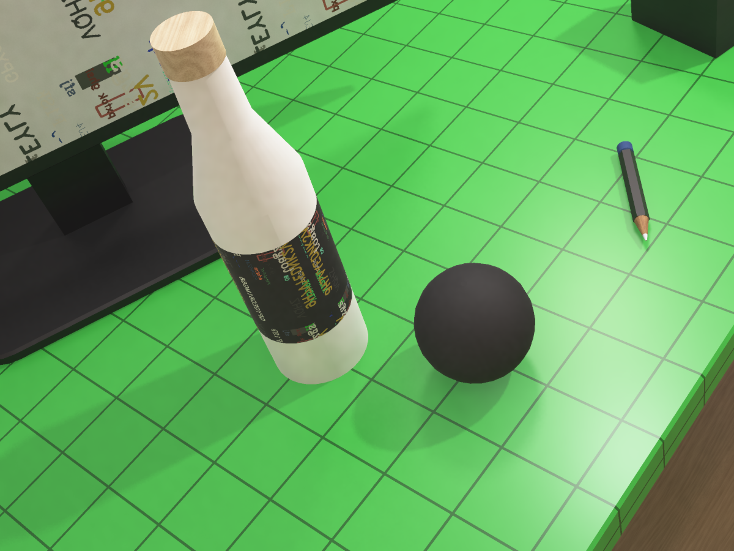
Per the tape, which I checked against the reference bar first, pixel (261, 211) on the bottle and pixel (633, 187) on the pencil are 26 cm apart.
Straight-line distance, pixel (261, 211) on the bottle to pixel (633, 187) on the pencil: 26 cm.
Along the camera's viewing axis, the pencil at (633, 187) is 62.5 cm out.
